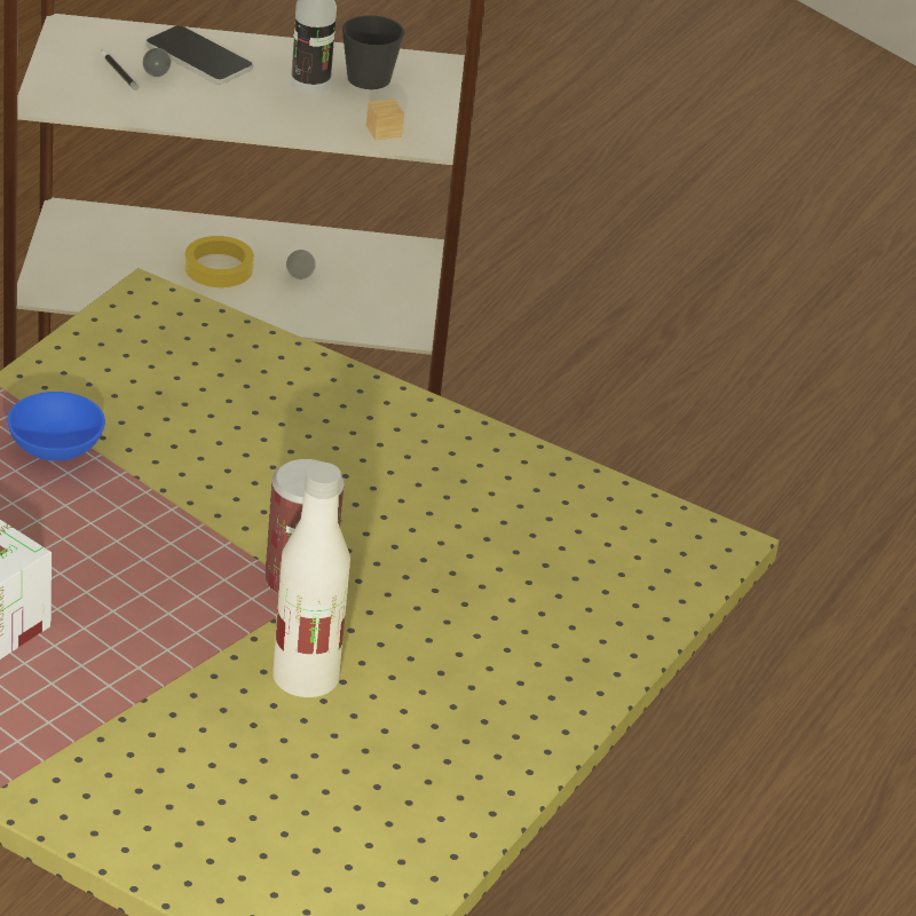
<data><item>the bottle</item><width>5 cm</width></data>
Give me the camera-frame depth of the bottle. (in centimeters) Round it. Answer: 218
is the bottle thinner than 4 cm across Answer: no
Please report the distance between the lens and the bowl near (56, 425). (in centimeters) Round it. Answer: 250
